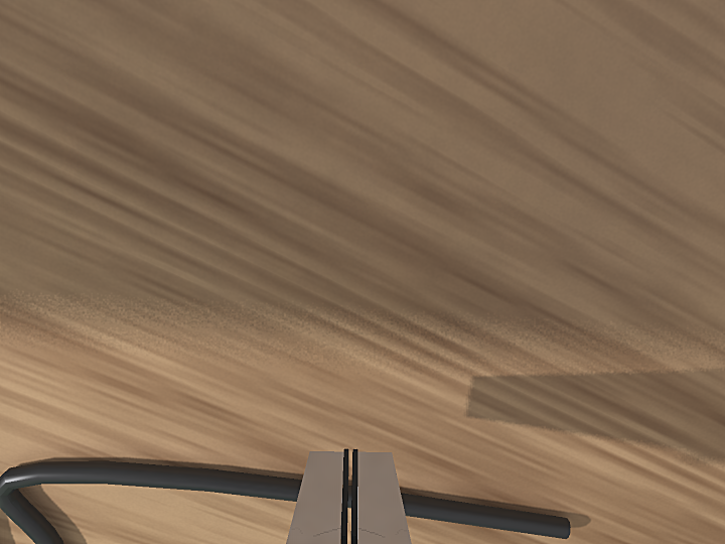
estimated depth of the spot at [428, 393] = 0.142m
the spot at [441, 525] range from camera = 0.162m
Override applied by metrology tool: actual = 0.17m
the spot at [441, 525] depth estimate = 0.17m
